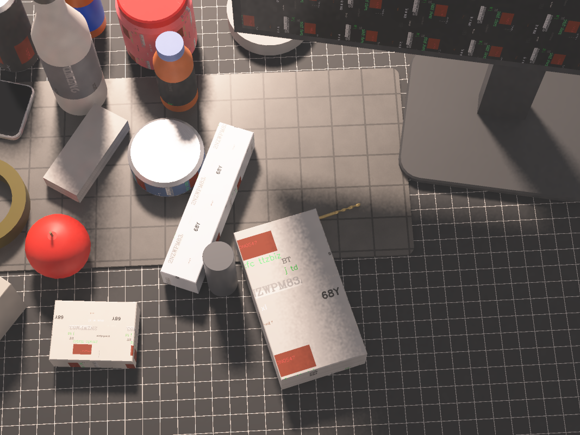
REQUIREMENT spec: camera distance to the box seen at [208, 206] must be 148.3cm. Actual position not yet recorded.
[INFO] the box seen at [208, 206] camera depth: 124.6cm
